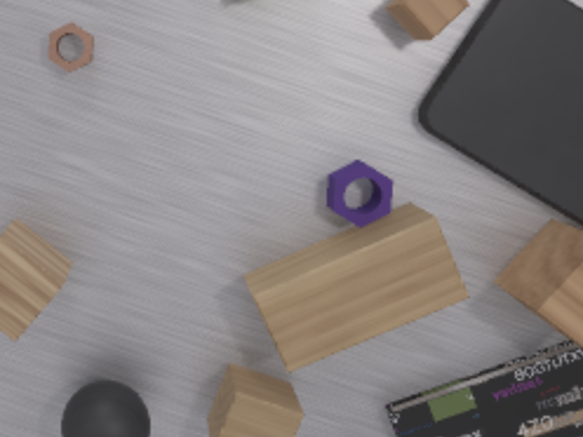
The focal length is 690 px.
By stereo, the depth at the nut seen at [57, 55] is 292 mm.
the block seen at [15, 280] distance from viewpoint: 286 mm
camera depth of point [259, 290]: 315 mm
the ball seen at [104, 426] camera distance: 303 mm
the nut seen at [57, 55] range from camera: 292 mm
